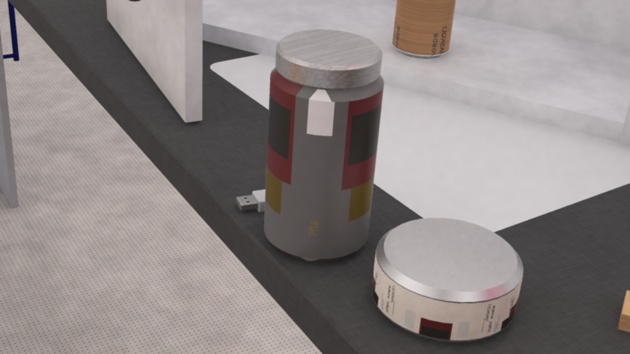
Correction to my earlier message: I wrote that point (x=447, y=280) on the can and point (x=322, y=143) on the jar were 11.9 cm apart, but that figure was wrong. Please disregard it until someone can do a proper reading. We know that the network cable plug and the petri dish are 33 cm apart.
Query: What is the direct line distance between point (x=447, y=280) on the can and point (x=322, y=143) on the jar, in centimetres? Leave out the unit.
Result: 10.5
